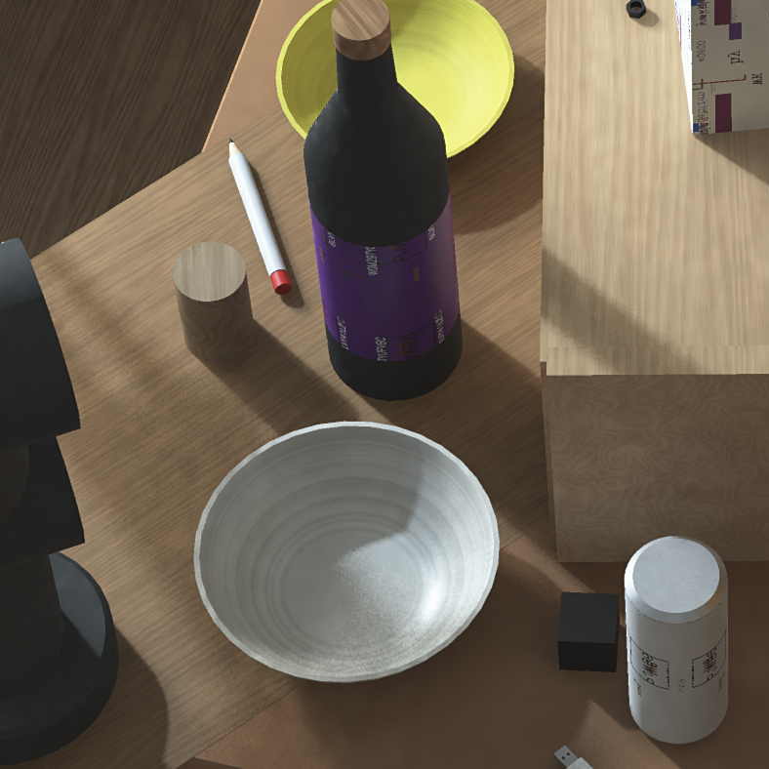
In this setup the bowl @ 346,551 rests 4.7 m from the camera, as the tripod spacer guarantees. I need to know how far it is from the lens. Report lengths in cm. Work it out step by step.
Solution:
Depth ≈ 470.0 cm (as stated)
There's nothing to calculate: the depth is 470.0 cm.
